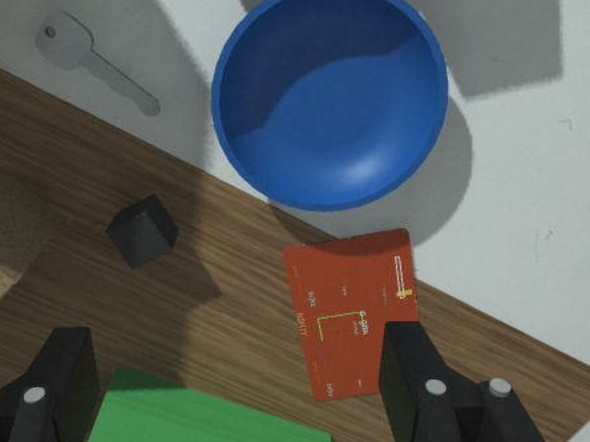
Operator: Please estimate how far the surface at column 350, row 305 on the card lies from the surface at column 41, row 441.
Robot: ~160 mm
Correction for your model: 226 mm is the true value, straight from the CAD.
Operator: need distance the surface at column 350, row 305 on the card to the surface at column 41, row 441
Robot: 226 mm
